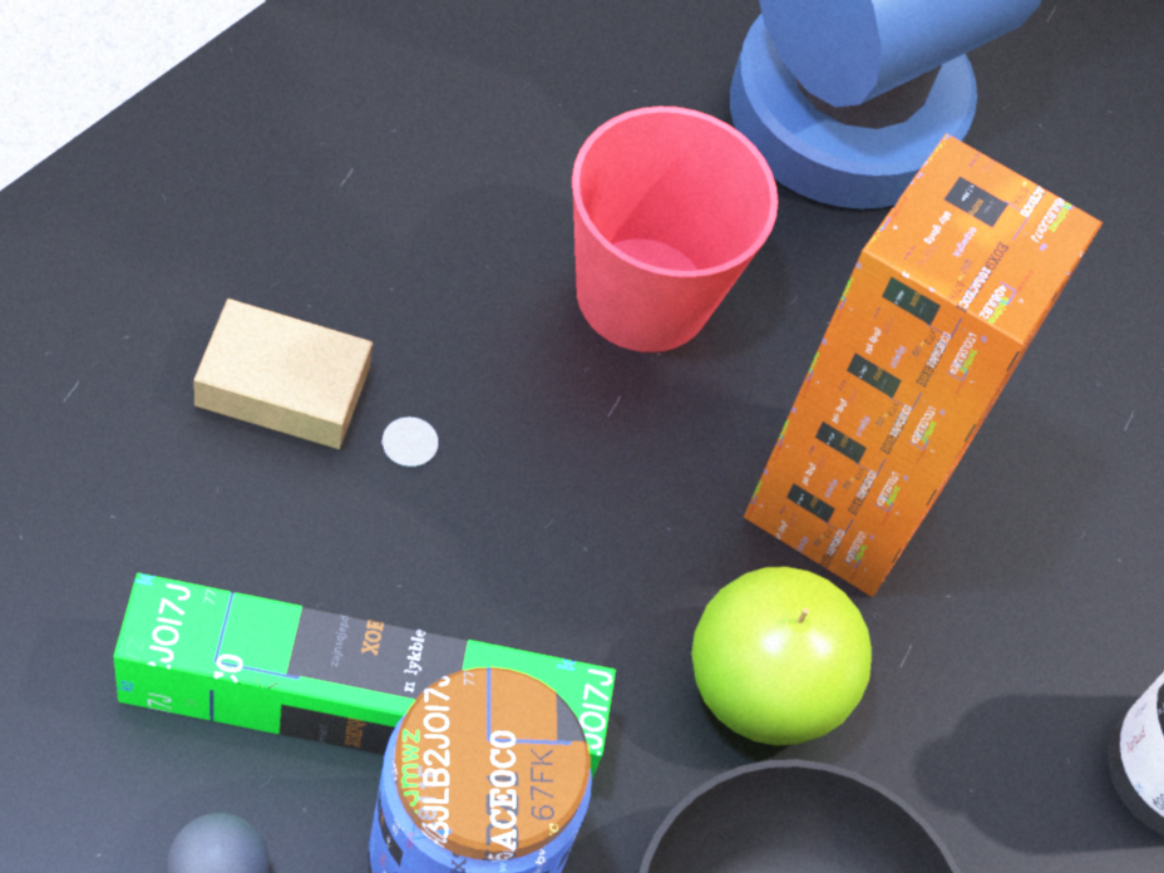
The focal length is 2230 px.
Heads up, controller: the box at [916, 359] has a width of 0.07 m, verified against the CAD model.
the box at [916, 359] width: 0.07 m
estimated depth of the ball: 0.88 m
